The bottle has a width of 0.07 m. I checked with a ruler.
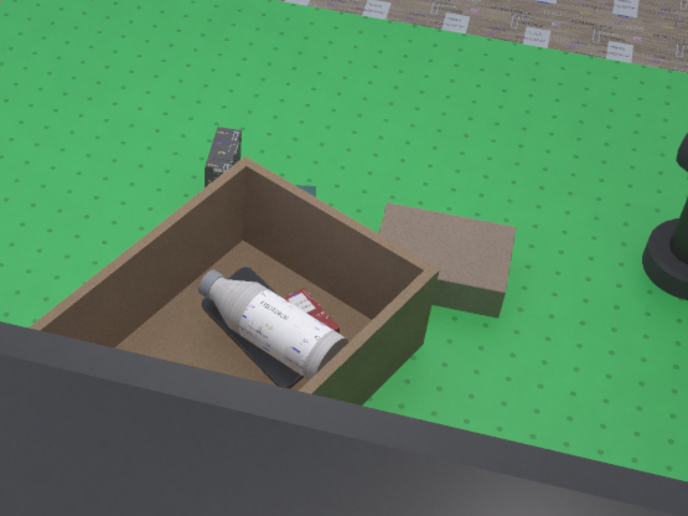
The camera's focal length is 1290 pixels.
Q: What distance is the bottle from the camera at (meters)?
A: 1.73 m.
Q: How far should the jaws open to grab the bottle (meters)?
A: 0.07 m.
